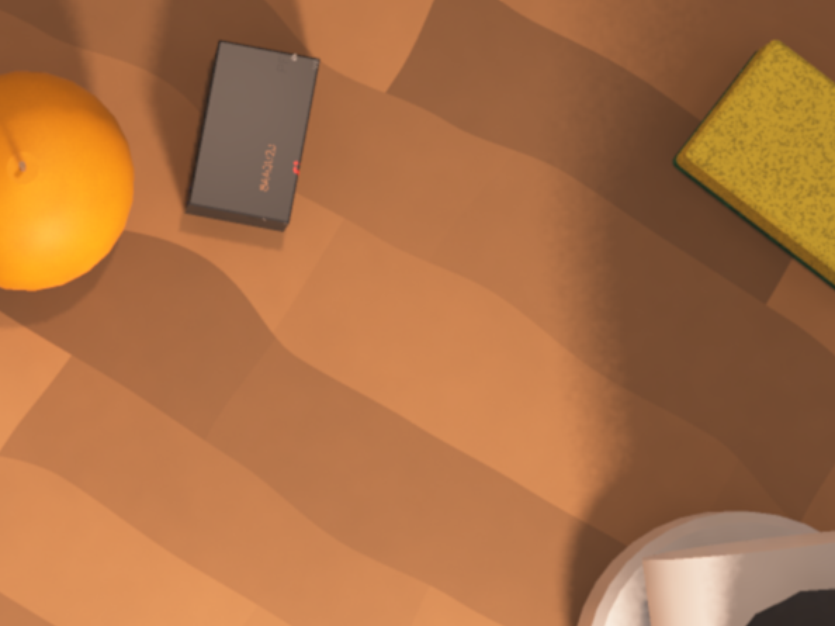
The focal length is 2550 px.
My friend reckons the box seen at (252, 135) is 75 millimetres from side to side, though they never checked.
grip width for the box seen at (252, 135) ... 40 millimetres
